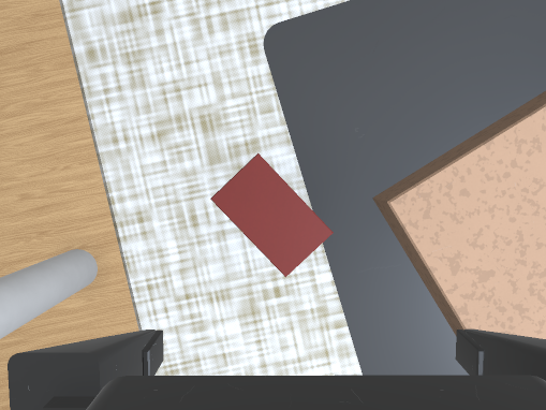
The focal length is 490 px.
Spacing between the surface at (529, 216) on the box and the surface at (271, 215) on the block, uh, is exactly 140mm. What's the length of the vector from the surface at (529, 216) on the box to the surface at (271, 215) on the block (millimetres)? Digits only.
140
